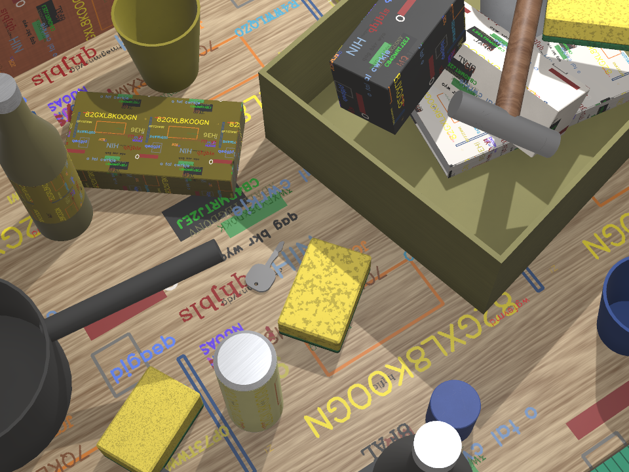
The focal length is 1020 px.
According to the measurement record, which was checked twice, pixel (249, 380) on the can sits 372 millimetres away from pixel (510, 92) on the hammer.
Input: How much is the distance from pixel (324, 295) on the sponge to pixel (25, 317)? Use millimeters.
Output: 292
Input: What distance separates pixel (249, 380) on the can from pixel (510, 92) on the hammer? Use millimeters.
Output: 372
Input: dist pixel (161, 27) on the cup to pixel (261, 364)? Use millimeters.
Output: 454
